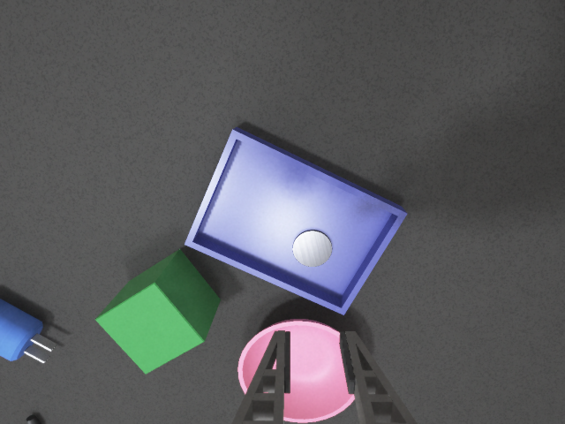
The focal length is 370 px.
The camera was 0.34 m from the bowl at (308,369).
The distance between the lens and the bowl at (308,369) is 0.34 m.
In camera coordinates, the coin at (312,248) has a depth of 0.3 m.
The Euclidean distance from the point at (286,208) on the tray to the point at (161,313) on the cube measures 0.12 m.
